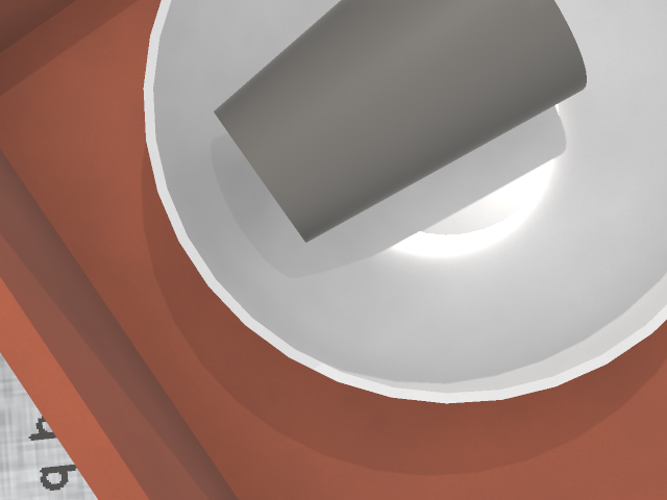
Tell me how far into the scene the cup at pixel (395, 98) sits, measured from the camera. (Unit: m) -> 0.384 m.
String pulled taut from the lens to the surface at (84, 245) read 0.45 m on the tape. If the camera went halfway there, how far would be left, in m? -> 0.225 m.
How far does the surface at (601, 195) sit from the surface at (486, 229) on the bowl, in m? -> 0.039 m.
